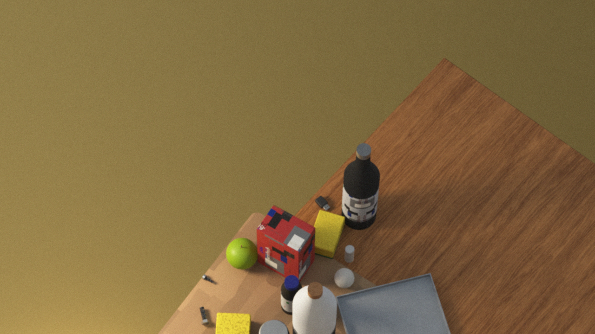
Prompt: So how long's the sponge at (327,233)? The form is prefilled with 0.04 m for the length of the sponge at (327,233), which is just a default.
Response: 0.1 m

